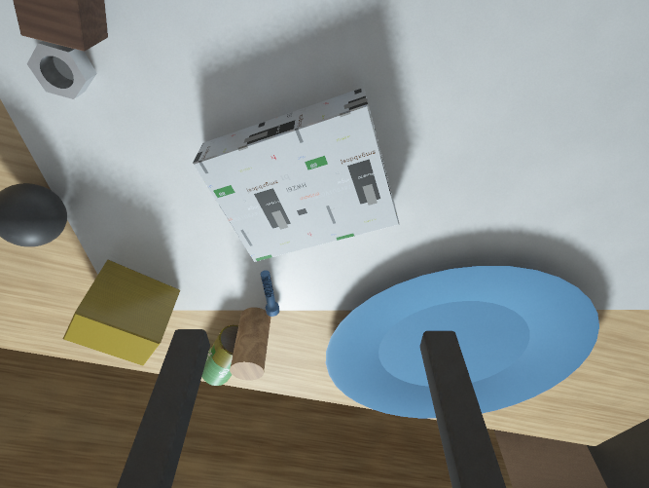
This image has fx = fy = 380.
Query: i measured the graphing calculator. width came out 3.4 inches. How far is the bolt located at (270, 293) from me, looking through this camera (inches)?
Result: ~12.9 inches
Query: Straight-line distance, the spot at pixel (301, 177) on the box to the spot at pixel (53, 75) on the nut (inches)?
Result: ~5.9 inches
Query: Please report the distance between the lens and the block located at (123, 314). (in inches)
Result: ~11.4 inches
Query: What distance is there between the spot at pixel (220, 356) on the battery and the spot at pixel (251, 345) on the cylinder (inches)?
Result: ~2 inches
